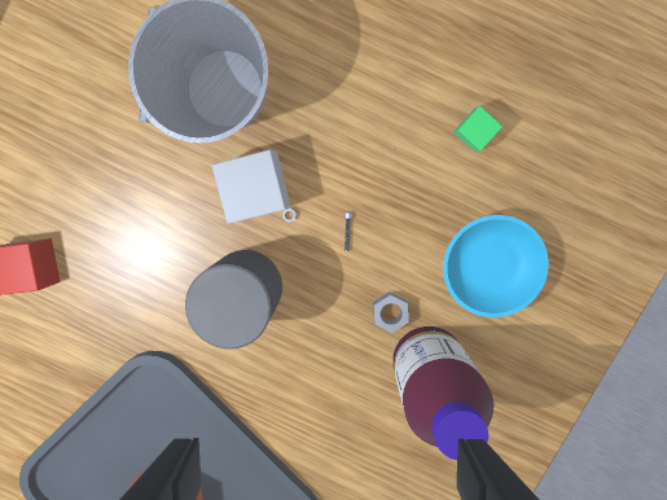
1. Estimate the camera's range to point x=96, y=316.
Around 46.4 centimeters.
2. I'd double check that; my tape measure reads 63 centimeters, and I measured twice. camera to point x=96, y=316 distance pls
63 centimeters.
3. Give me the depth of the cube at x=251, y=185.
Around 55.1 centimeters.
